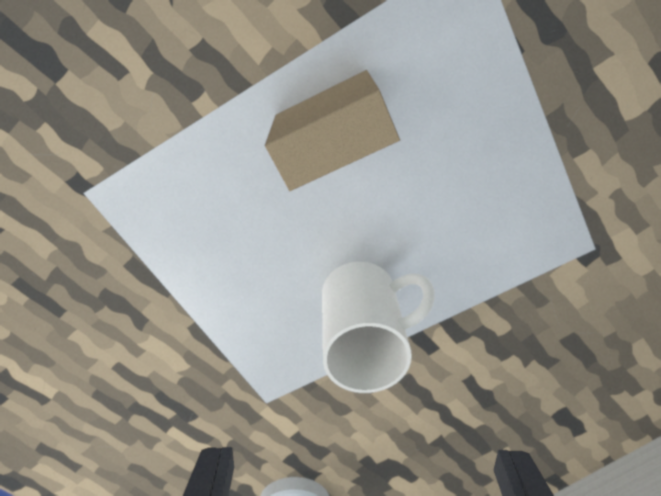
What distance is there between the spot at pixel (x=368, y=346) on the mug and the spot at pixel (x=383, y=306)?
about 7.2 centimeters
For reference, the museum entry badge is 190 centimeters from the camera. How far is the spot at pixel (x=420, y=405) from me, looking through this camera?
about 57.1 centimeters
